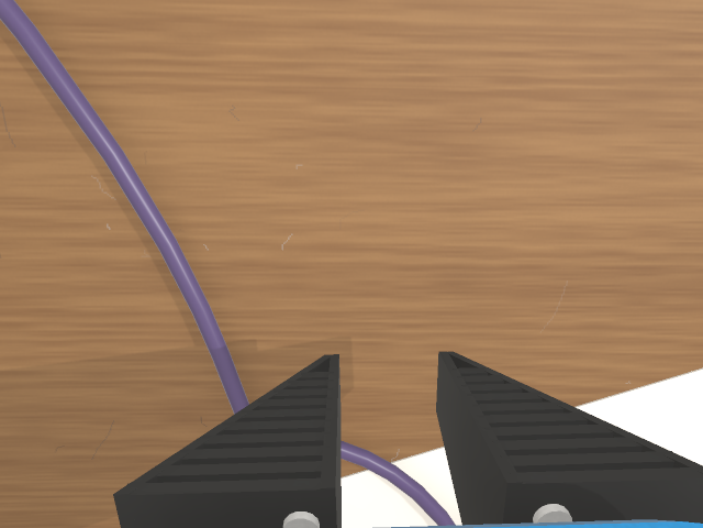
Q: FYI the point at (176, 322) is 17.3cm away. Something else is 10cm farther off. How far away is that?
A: 27.3cm.
